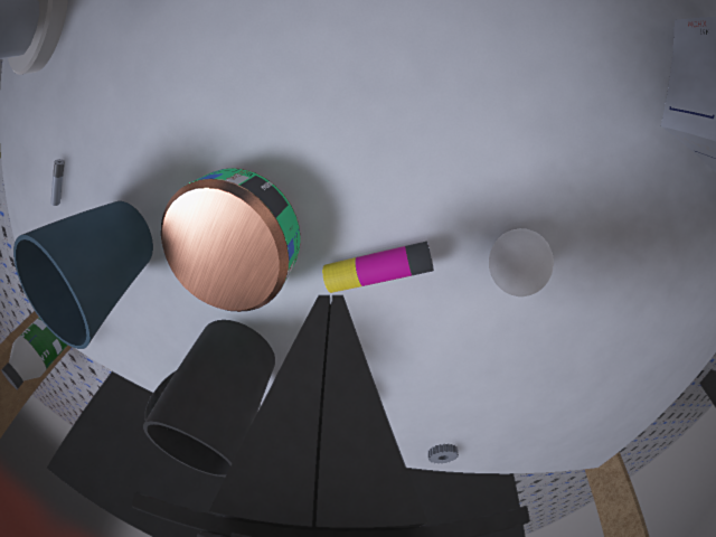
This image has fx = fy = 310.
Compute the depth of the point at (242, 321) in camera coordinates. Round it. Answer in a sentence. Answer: The point at (242, 321) sits about 23cm away.
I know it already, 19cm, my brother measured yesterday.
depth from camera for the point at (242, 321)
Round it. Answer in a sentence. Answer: You said it's 19cm.
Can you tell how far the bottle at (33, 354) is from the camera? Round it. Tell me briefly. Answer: Depth: 16cm.
